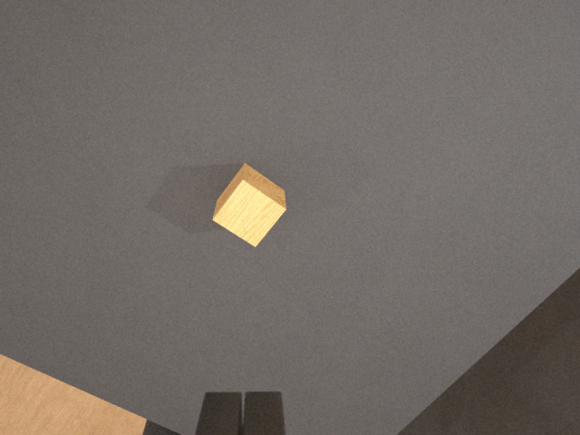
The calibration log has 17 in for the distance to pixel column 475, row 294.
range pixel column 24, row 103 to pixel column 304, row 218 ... 9 in
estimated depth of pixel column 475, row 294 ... 17 in
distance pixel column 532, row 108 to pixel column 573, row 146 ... 2 in
